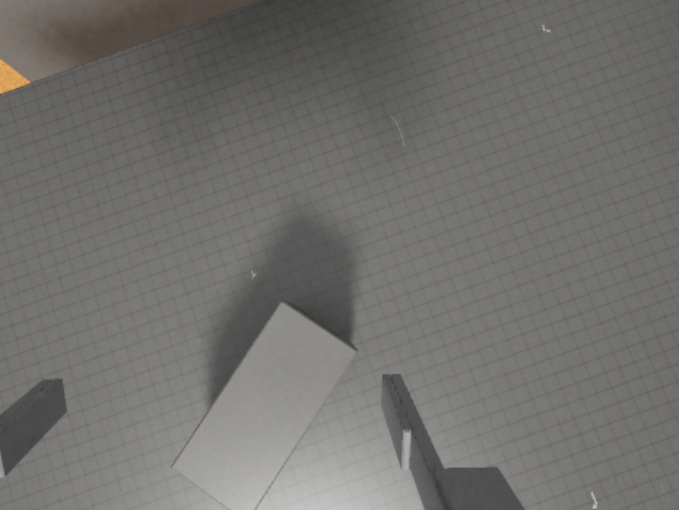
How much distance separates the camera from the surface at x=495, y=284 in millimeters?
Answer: 266 millimeters.
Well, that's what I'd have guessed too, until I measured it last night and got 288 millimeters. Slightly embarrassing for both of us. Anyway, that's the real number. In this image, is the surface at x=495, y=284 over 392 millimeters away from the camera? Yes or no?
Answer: No.
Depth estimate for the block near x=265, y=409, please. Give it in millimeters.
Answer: 212 millimeters.
